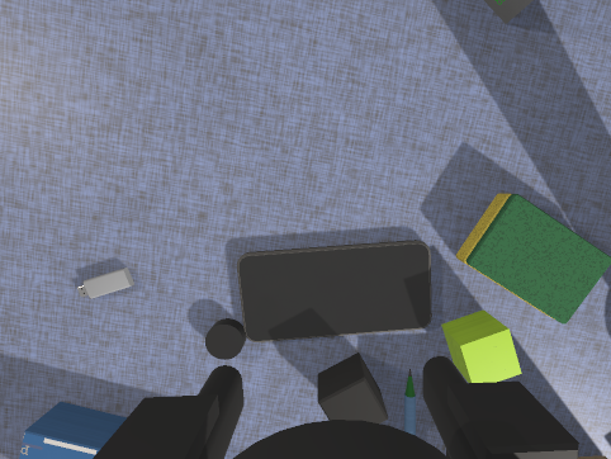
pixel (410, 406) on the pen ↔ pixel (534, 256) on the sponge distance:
5.8 inches
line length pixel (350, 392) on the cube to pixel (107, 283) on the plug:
7.5 inches
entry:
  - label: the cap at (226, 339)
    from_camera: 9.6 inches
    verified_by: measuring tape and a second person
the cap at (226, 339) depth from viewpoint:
9.6 inches
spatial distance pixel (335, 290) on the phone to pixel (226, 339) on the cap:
3.5 inches
